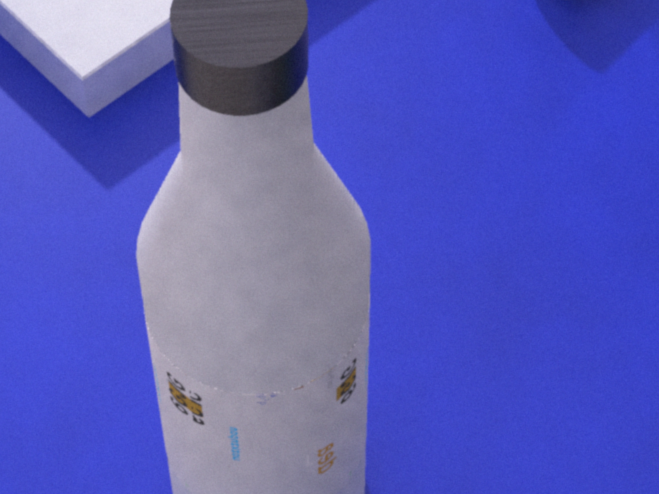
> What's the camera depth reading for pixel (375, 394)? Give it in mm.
645
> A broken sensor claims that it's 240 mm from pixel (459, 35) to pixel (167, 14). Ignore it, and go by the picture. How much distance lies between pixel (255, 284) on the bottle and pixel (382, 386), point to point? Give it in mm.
172
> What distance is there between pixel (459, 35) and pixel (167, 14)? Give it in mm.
107
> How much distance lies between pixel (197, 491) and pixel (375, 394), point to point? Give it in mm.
90
